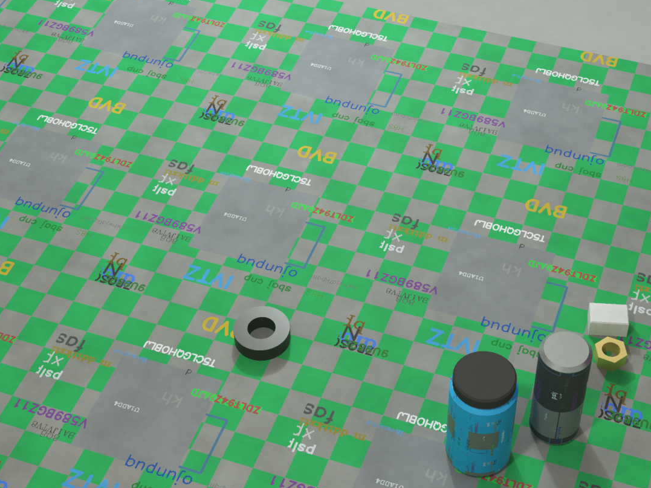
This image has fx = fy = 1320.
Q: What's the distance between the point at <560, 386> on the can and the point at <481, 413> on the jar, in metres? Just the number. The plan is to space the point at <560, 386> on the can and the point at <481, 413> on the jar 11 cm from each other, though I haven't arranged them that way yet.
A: 0.09
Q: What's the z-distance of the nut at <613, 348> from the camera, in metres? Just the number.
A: 1.47
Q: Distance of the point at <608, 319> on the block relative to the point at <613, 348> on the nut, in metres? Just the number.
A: 0.03
